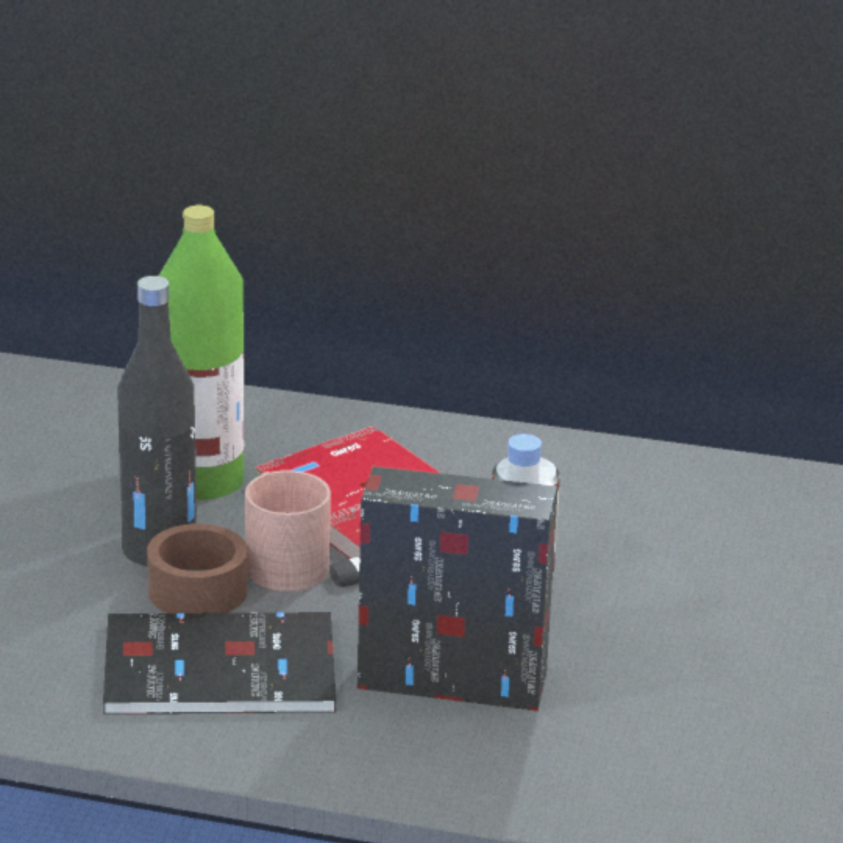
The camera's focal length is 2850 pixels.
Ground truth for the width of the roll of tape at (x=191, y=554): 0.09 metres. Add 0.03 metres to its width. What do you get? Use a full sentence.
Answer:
That would be 0.12 metres.
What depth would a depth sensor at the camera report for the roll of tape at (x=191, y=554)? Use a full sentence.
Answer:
The z-distance from the camera to the roll of tape at (x=191, y=554) is 2.72 metres.
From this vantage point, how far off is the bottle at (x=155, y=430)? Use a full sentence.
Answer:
The depth at the bottle at (x=155, y=430) is 2.65 metres.
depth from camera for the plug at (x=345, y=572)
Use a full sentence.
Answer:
In camera coordinates, the plug at (x=345, y=572) has a depth of 2.69 metres.
